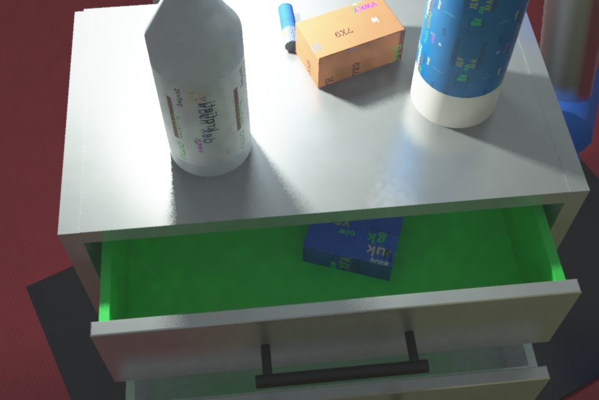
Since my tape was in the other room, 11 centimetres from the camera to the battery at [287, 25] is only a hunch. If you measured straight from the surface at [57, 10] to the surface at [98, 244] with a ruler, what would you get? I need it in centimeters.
Approximately 202.6 centimetres.
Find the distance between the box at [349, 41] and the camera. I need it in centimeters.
Approximately 68.9 centimetres.
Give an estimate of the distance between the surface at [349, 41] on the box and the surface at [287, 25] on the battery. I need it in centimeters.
Approximately 7.3 centimetres.
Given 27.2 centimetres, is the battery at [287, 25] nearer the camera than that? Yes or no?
No.
